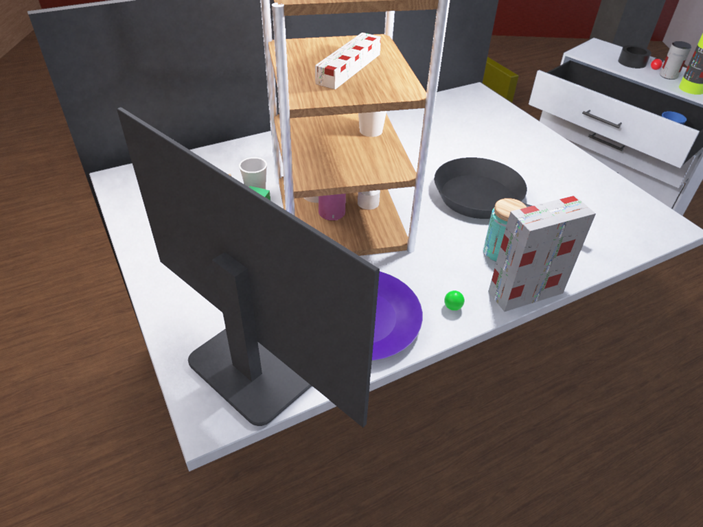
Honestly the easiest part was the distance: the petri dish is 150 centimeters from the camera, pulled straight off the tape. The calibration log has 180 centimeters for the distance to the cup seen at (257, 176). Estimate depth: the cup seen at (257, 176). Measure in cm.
180 centimeters.
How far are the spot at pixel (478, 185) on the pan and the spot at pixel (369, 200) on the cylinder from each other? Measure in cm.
Around 43.1 centimeters.
